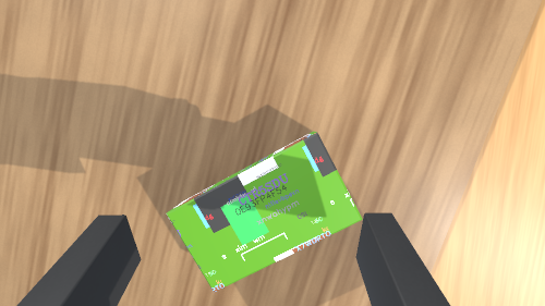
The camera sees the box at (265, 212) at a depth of 5 inches.
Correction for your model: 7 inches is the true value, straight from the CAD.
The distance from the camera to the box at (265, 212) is 7 inches.
